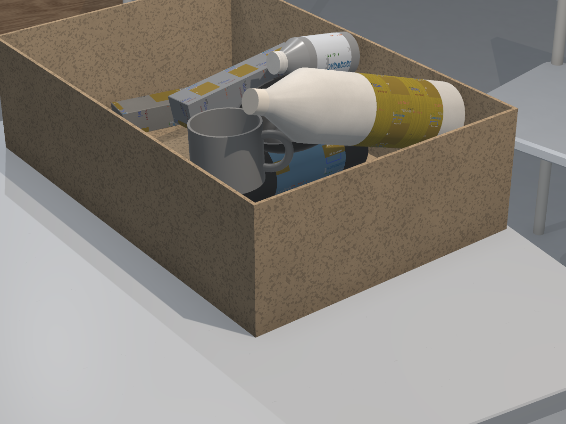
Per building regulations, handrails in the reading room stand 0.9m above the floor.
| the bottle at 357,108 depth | 1.6m |
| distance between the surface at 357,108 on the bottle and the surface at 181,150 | 0.4m |
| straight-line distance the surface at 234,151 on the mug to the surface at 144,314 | 0.2m |
